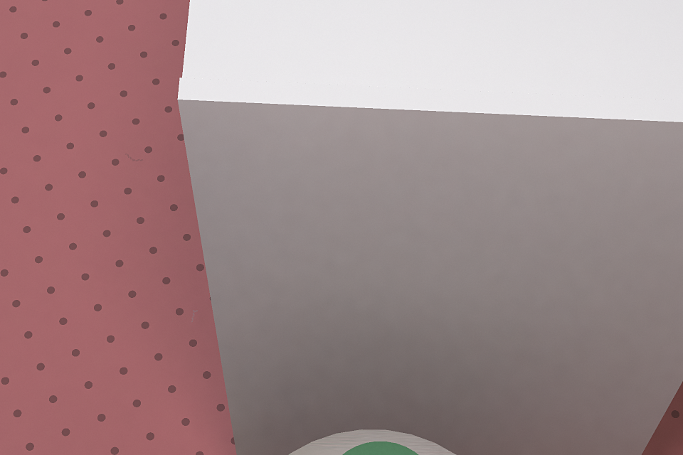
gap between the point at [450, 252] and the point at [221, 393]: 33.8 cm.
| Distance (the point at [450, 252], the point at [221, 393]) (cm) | 33.8 |
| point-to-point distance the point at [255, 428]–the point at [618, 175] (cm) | 27.8 |
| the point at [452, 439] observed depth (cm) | 72.2 |
